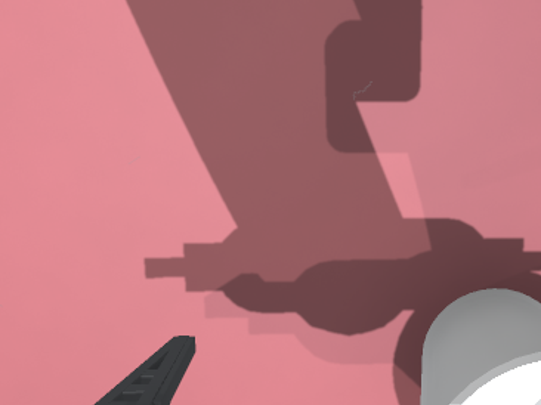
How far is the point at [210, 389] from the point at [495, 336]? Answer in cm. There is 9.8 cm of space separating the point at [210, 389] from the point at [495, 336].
Based on your figure, 9.8 cm.

